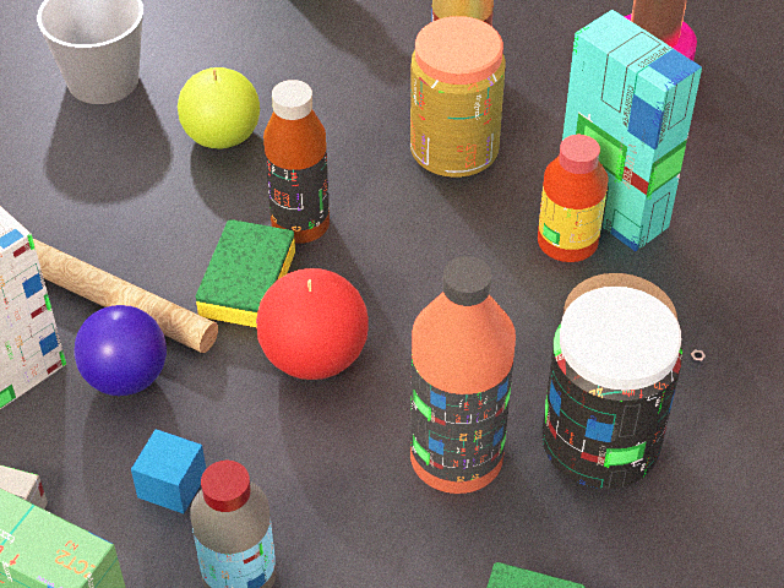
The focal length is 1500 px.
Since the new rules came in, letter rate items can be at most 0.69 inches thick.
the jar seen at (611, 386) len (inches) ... 5.8
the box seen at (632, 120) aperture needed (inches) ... 3.8
